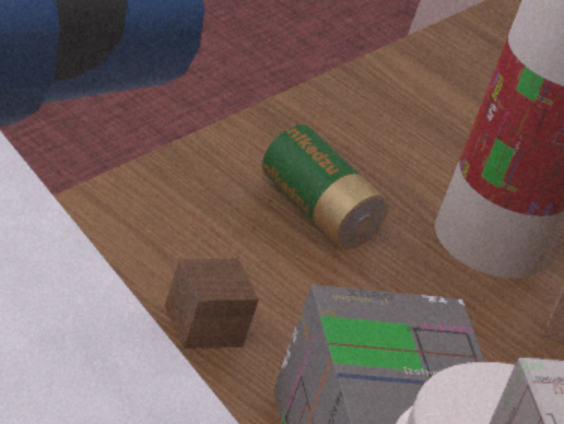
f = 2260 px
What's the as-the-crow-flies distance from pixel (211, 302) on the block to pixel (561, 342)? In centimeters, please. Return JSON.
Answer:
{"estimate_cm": 19.3}
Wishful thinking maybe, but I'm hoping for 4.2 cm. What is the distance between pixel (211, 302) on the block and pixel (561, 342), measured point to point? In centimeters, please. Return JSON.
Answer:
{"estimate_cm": 19.3}
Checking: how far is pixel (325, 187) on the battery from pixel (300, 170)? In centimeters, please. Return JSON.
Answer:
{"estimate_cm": 1.8}
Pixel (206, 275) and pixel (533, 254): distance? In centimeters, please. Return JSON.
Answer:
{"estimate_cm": 19.3}
